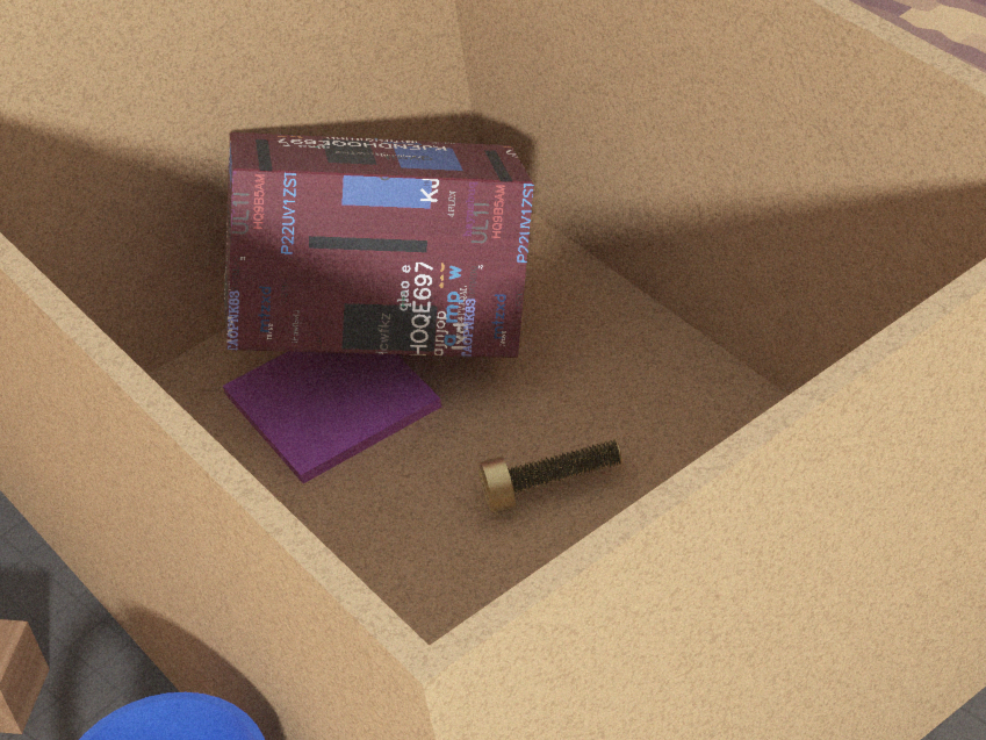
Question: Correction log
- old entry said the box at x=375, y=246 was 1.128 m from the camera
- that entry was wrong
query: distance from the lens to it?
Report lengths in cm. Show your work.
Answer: Real span ≈ 13.0 cm
Edges: (227, 240), (526, 250)
Span in the image = sqrt((526 - 227)^2 + (250 - 240)^2) = 299 px
Focal length ≈ 2000 px
Depth = focal length * real span / span in the image = 2000 * 13.0 / 299 = 87.0 cm
